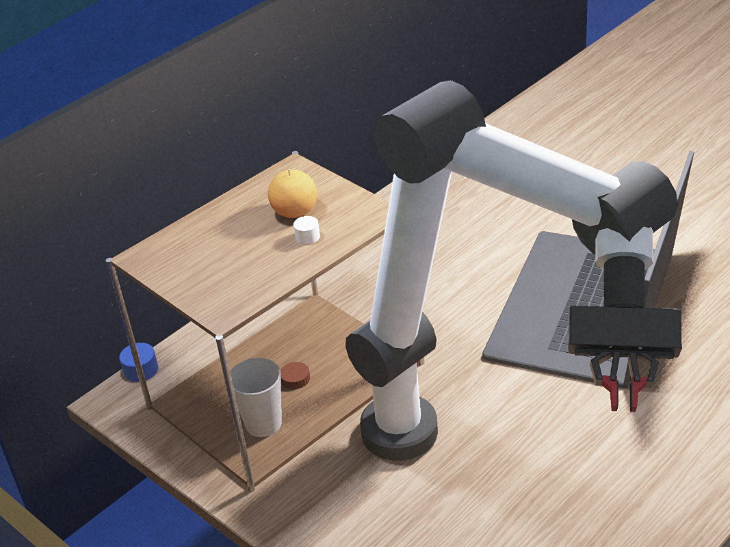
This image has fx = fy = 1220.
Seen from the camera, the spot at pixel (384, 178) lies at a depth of 290 centimeters.
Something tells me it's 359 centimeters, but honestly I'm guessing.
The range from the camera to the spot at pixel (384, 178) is 290 centimeters.
